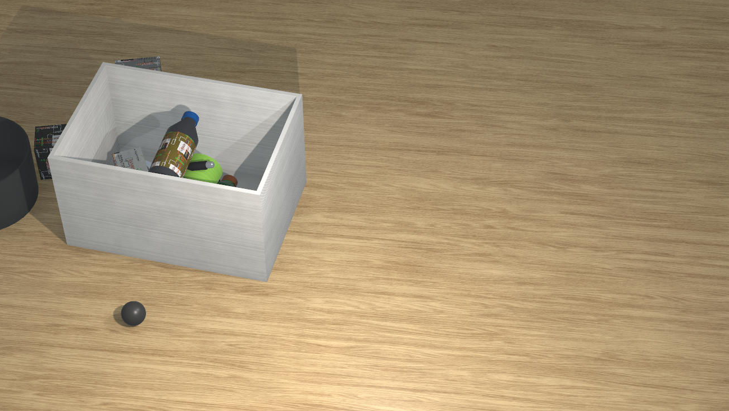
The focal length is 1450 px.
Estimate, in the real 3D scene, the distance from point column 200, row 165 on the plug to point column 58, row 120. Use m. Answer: 0.46
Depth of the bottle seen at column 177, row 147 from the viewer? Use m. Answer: 2.53
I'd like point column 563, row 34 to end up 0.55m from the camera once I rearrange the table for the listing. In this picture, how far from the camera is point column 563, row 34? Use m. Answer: 3.05
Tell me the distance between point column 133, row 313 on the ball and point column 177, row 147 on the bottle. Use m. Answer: 0.3
